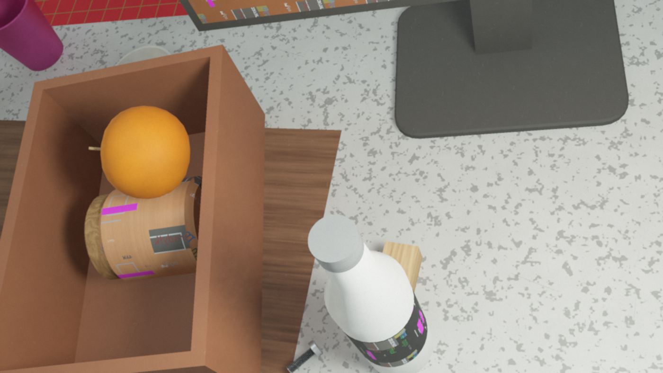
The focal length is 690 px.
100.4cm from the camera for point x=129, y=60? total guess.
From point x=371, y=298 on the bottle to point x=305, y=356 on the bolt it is 18.2cm.
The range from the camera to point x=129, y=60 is 82cm.
